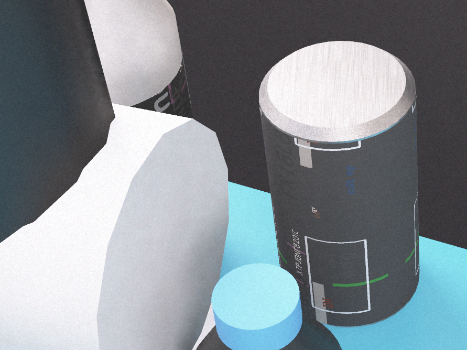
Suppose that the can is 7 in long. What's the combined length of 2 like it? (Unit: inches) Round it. 14 in
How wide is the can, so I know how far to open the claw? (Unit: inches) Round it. 3 in
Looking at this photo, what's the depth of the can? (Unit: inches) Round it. 27 in
